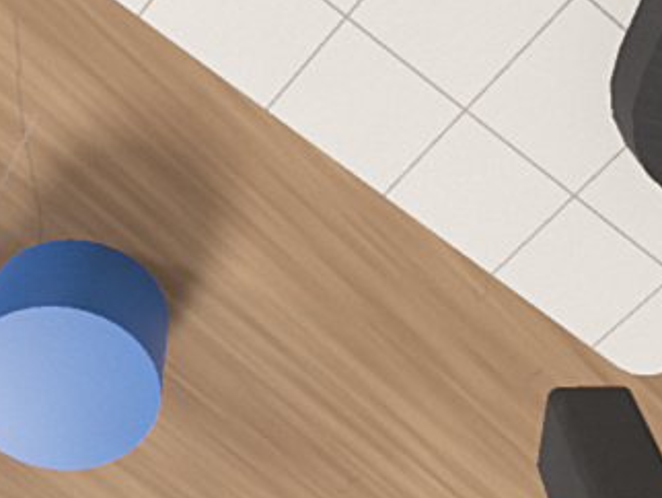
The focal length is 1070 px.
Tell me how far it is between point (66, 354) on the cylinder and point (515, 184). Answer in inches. 3.9
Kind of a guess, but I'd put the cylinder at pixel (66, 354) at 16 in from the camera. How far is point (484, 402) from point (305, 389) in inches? 1.7
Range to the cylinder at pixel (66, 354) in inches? 8.2
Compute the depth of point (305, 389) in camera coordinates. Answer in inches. 9.9
